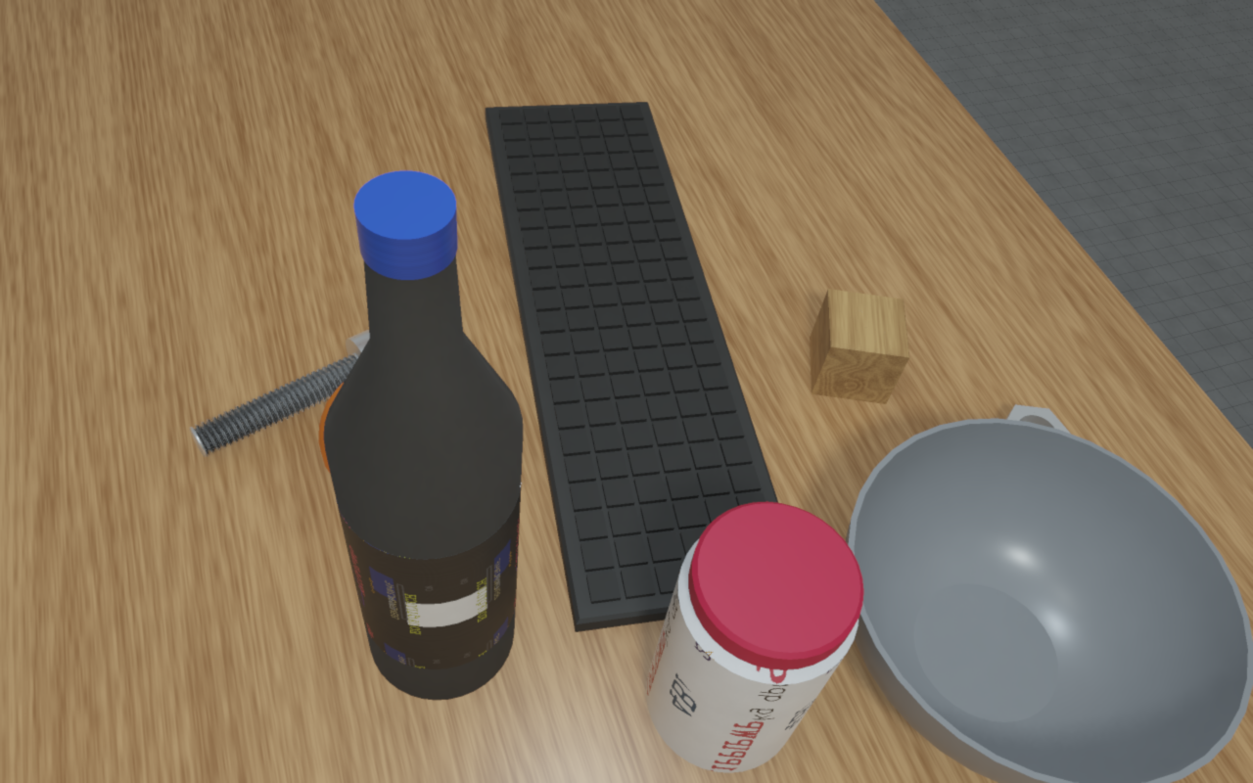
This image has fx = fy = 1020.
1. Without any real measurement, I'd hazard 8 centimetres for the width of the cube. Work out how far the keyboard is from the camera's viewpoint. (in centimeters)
65 centimeters
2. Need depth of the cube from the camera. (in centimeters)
63.1 centimeters
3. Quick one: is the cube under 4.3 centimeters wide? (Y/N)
N
